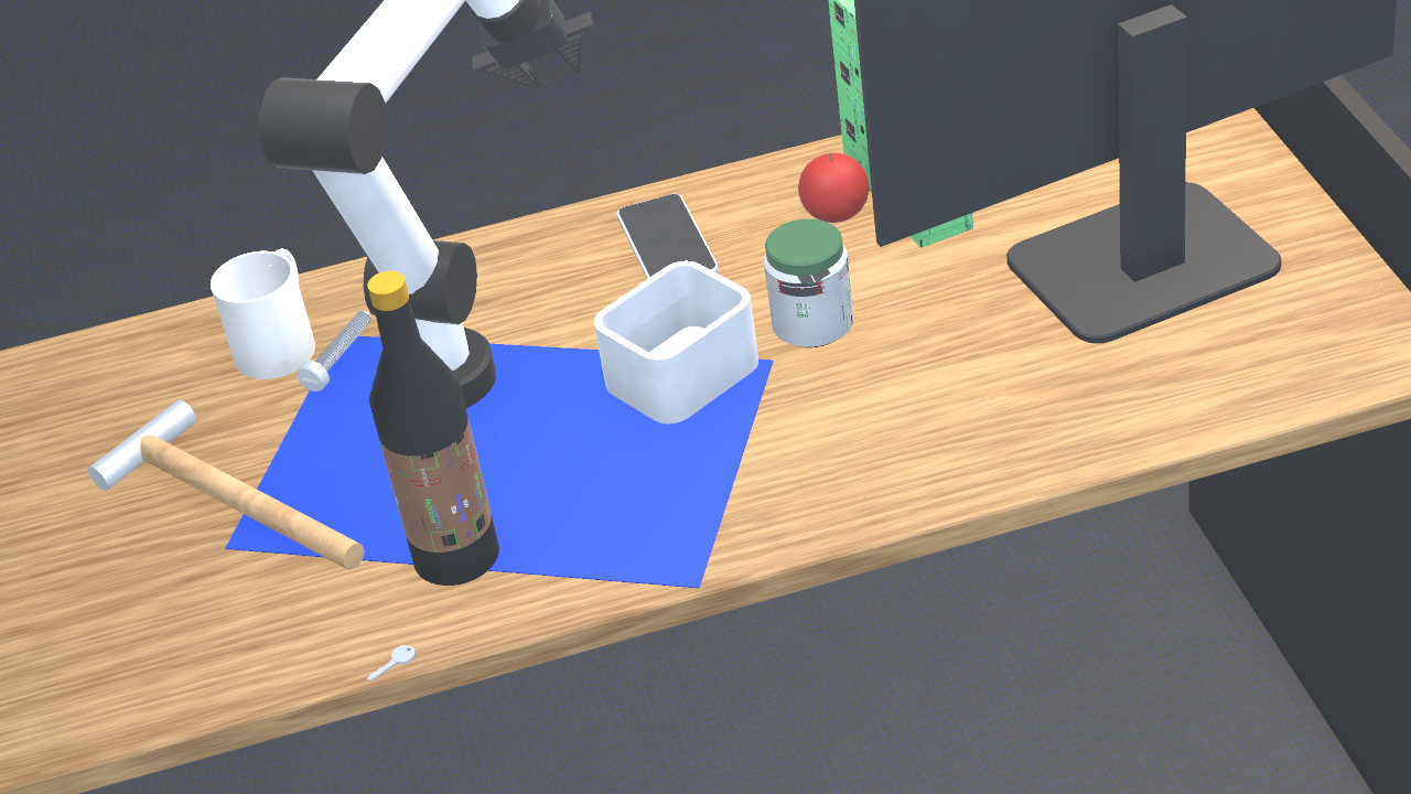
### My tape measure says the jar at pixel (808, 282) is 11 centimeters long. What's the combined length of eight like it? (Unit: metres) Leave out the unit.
0.88

